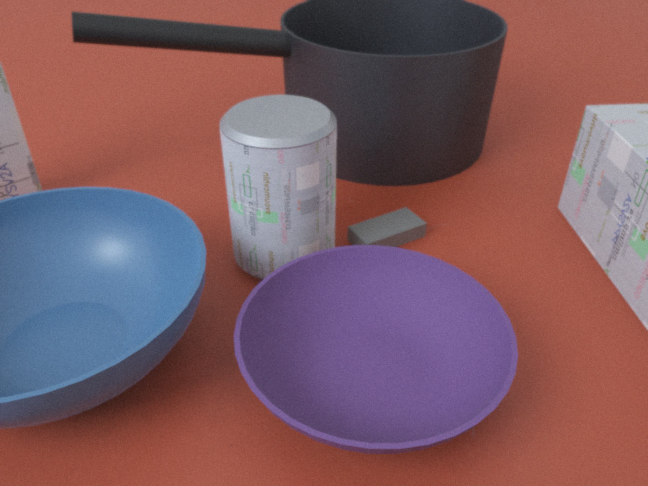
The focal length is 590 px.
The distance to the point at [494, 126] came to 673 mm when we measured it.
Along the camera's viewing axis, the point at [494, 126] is 673 mm out.
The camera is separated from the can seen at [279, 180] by 391 mm.
